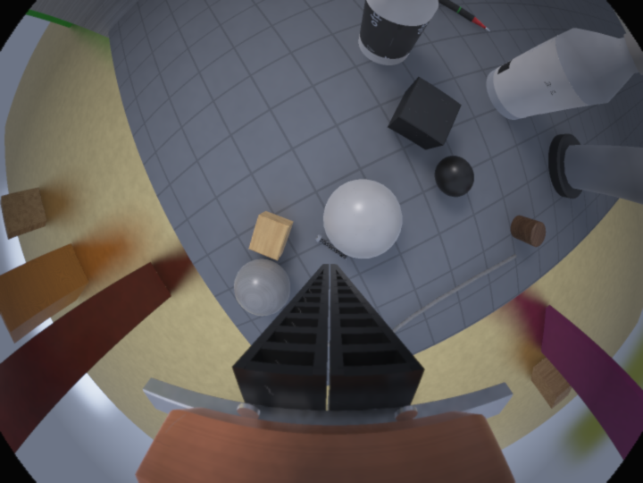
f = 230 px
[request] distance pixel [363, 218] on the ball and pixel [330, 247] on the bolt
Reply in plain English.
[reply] A straight line from pixel [363, 218] on the ball to pixel [330, 247] on the bolt would be 7.6cm long.
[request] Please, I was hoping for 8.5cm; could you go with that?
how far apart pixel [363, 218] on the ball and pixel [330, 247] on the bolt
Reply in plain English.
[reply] The segment joining pixel [363, 218] on the ball and pixel [330, 247] on the bolt has a length of 7.6cm.
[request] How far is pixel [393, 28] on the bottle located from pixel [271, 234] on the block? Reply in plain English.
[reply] A string stretched from pixel [393, 28] on the bottle to pixel [271, 234] on the block would measure 20.6cm.
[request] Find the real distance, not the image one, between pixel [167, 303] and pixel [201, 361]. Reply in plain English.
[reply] Pixel [167, 303] and pixel [201, 361] are 47cm apart.
